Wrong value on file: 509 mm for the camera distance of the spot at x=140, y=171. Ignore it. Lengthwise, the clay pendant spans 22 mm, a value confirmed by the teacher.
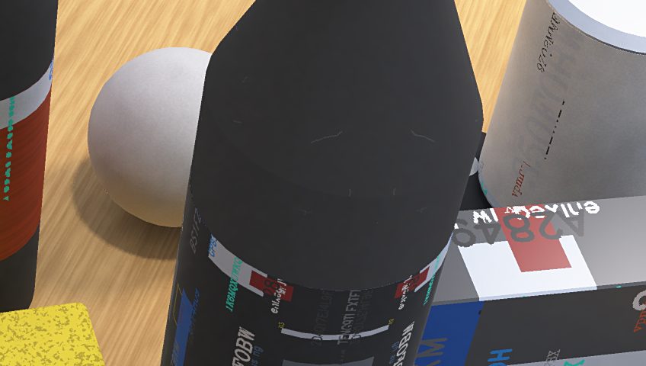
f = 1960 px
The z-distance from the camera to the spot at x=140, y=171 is 699 mm.
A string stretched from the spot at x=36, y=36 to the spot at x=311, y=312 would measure 136 mm.
